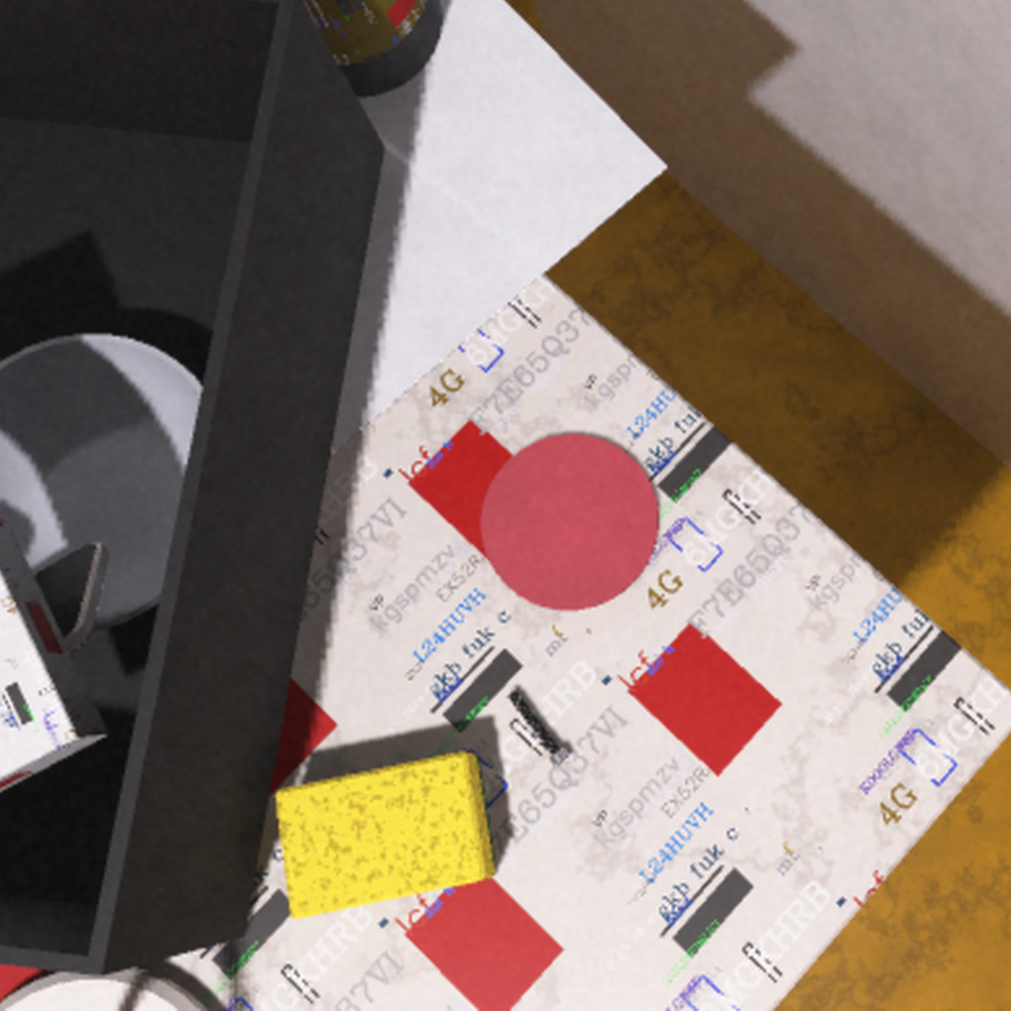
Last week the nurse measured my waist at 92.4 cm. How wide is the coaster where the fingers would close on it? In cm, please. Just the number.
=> 8.7
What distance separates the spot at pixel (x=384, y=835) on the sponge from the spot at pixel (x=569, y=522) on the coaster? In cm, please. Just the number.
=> 17
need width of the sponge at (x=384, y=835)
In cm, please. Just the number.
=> 5.7
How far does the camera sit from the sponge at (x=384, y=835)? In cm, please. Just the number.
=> 72.8
